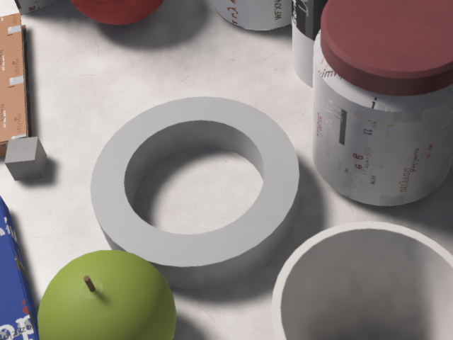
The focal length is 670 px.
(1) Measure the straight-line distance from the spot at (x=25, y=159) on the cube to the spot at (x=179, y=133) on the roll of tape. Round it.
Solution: About 0.09 m, straight-line.
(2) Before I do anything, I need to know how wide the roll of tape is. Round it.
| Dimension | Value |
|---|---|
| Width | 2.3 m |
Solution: It looks closer to 0.11 m, so I'd double-check that 2.3 m.
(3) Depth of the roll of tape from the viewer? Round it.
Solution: Its depth is about 0.39 m.
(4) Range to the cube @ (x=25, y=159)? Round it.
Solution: About 0.39 m.
